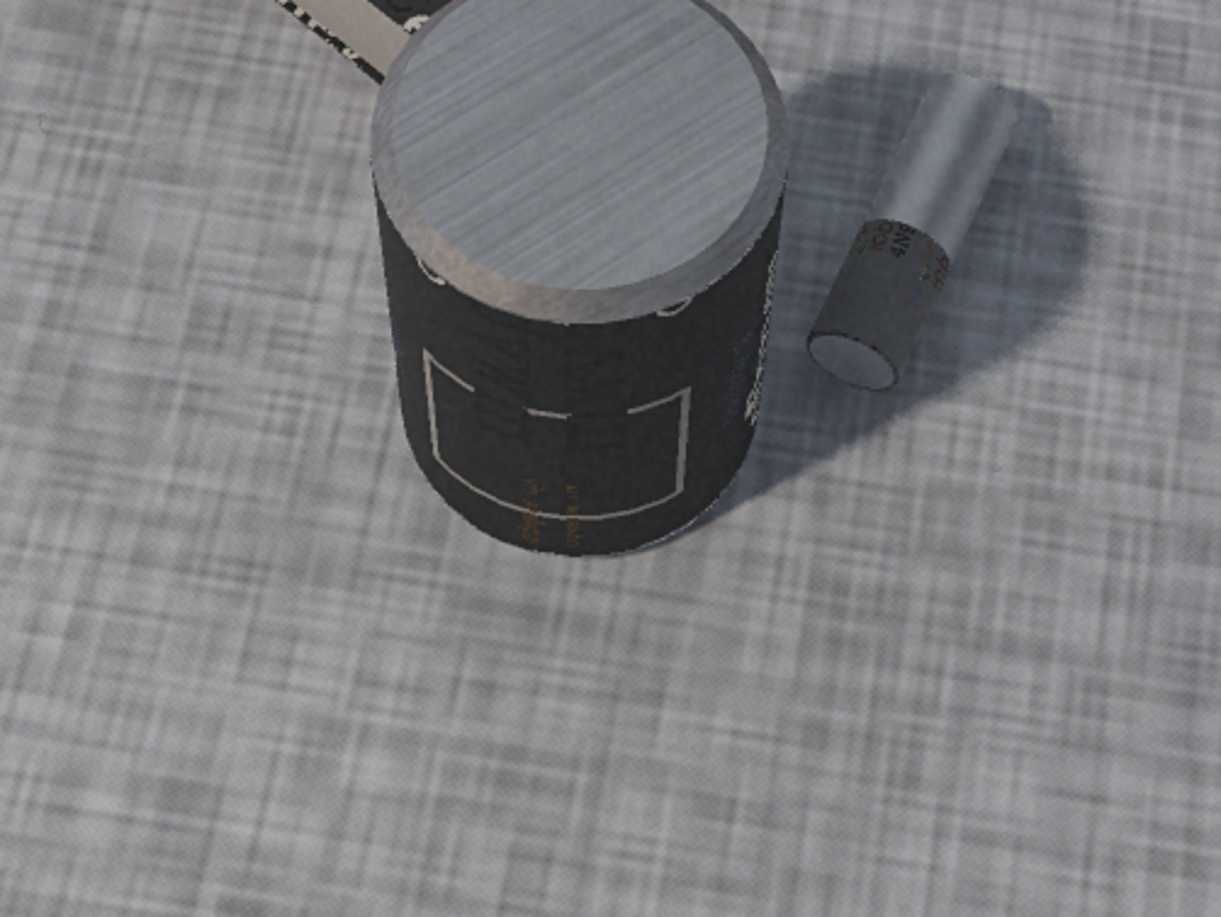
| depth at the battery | 0.614 m. |
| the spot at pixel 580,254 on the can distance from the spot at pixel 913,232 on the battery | 0.126 m. |
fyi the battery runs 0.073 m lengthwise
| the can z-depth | 0.507 m. |
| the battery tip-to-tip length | 0.073 m. |
